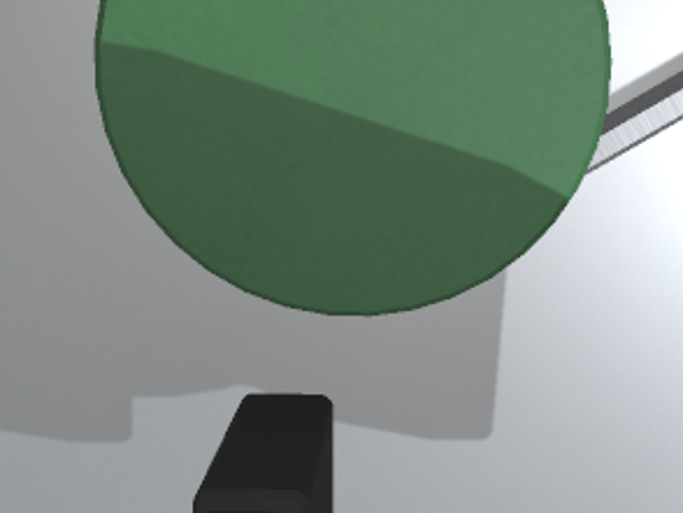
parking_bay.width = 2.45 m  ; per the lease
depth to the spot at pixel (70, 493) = 0.13 m
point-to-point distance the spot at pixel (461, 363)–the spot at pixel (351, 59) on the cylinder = 0.06 m
